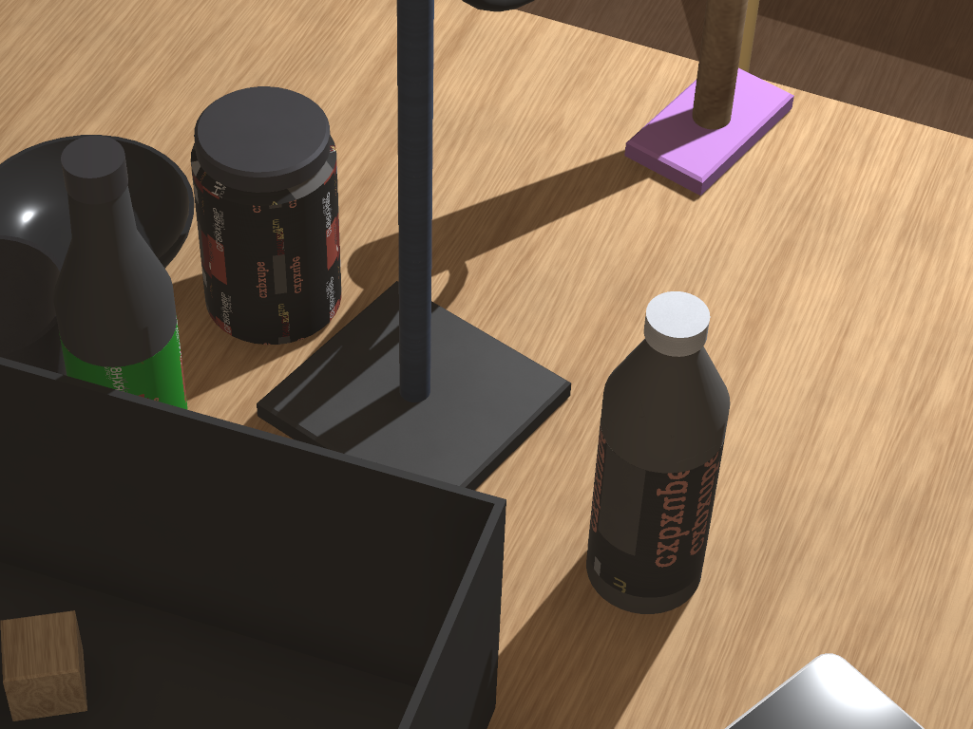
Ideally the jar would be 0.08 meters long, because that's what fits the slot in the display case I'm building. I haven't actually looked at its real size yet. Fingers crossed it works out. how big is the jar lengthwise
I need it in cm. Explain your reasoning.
Distance from the camera ≈ 121.0 cm
Edges: (261, 86), (270, 343)
Apparent size = √((270 - 261)² + (343 - 86)²) = 257 px
Focal length ≈ 2130 px
Actual size = distance from the camera × apparent size / focal length = 121.0 × 257 / 2130 = 14.6 cm
